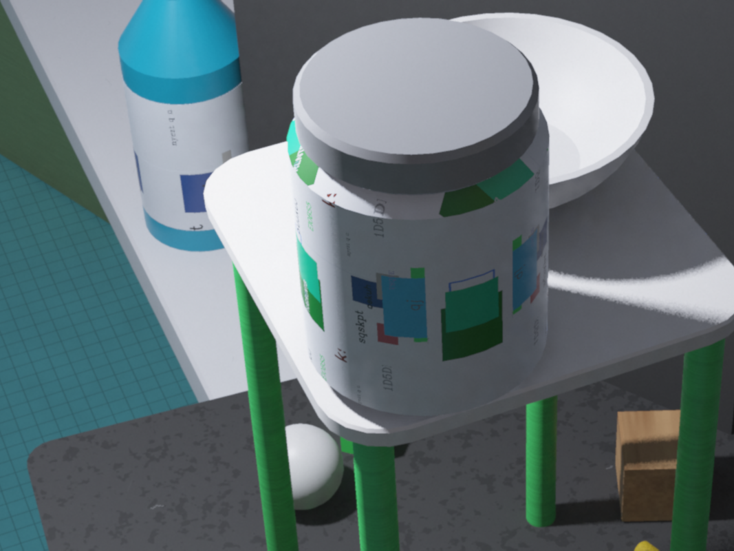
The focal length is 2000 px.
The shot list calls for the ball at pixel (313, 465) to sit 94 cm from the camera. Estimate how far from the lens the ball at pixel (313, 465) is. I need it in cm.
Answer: 91.7 cm, roughly.
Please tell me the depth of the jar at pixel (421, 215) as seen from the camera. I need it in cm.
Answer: It's about 58.5 cm away.
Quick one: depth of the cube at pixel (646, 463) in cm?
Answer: That's 90.3 cm.
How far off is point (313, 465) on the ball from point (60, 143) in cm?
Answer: My estimate is 151.7 cm.
